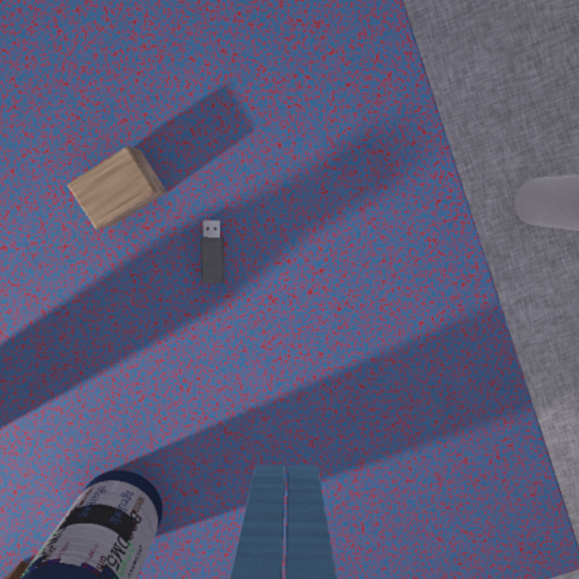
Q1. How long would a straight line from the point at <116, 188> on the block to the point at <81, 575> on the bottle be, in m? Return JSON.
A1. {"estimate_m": 0.234}

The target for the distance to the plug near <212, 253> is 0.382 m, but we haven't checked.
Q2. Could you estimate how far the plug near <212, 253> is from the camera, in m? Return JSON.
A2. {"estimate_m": 0.36}

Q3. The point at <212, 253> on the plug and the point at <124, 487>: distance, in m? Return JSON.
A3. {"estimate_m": 0.188}

